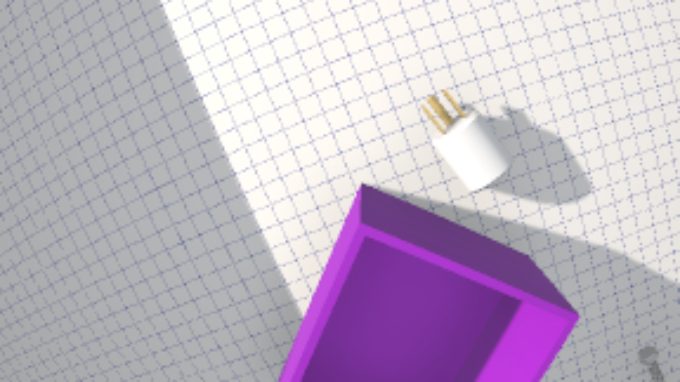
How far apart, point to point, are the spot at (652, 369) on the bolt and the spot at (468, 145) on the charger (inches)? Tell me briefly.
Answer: 8 in
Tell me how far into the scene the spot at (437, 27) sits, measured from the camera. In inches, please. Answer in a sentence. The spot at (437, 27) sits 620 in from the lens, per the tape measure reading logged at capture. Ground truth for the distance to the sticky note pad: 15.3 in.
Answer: I think there's been a mix-up: it looks like 9.9 in, not 620 in.
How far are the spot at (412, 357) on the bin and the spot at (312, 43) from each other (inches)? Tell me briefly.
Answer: Somewhere around 7.3 in.
